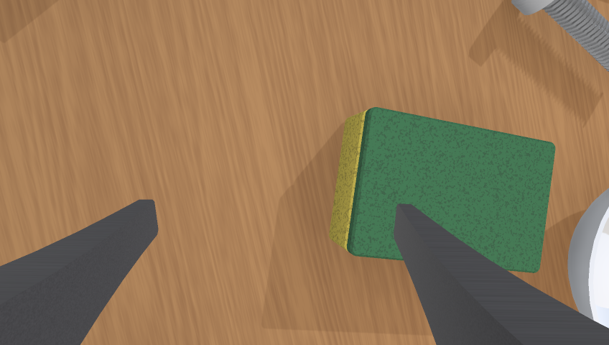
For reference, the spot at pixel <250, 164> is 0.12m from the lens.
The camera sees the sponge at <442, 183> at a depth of 0.11m.
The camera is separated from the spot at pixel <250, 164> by 0.12m.
